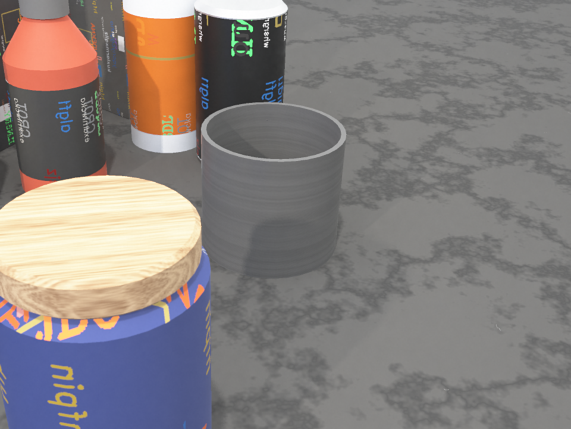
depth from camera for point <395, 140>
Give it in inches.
24
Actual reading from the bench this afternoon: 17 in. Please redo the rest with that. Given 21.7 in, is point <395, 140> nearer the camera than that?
yes
